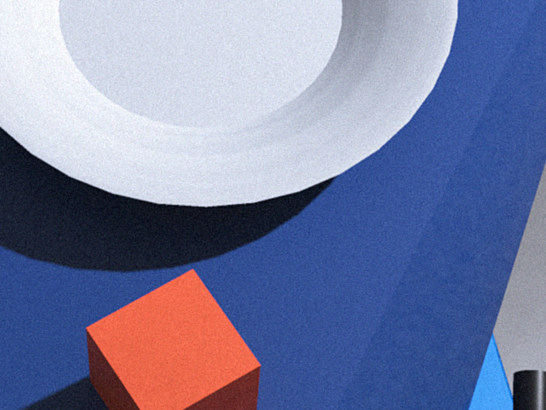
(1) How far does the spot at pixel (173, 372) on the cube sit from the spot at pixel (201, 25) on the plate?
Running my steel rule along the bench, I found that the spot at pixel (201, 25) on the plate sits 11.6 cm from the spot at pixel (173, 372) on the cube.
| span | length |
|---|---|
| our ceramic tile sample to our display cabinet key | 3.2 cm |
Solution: 11.6 cm
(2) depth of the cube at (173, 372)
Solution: 47.4 cm
